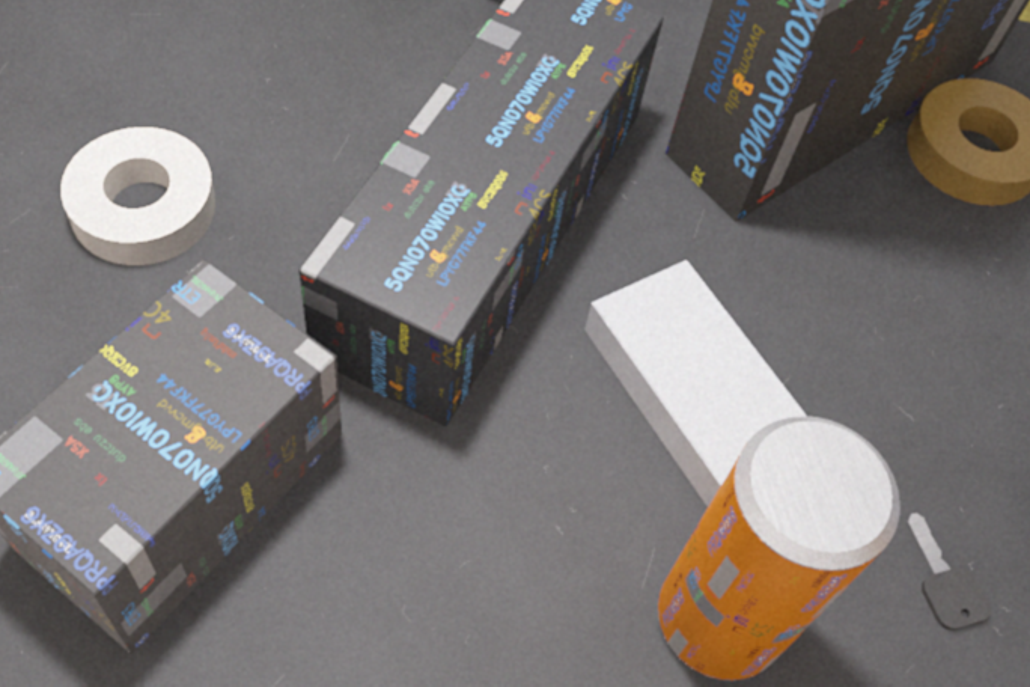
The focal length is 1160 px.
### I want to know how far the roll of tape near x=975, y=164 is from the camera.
~23.6 inches

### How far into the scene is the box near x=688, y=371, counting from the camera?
~20.3 inches

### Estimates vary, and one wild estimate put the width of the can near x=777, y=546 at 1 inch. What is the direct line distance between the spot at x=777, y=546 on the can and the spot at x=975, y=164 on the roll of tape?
~12.9 inches

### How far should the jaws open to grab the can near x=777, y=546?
~2 inches

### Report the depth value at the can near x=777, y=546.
~14.2 inches

